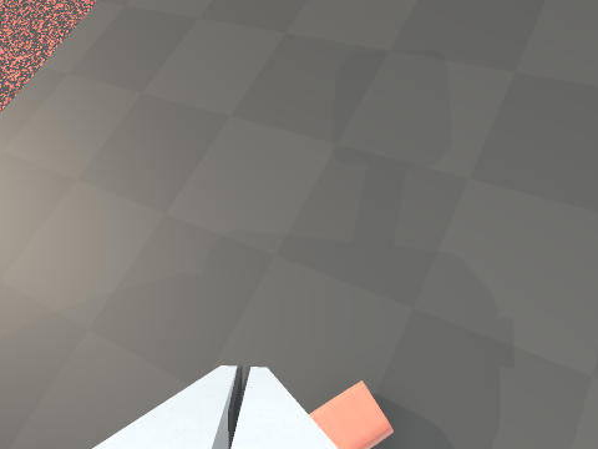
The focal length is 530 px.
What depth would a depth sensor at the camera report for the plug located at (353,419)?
About 164 mm
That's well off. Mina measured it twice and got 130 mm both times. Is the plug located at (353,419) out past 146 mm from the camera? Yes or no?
No
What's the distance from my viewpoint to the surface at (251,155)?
About 194 mm
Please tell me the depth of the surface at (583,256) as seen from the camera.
About 147 mm
